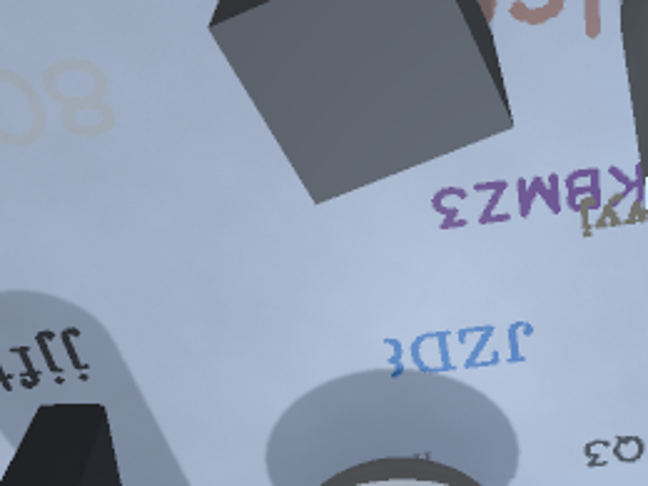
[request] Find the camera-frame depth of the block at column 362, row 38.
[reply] 8.8 in
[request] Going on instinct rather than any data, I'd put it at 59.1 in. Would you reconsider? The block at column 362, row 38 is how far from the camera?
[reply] 8.8 in
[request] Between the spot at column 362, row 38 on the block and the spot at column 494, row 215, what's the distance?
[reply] 4.6 in
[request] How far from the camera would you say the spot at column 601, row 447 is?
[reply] 15.3 in
